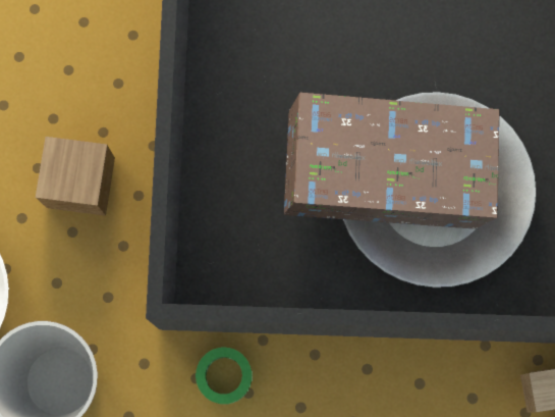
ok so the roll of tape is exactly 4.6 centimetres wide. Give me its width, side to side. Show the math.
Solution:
Physical size ≈ 4.6 cm (from the question)
There's nothing to calculate: the width is 4.6 cm.
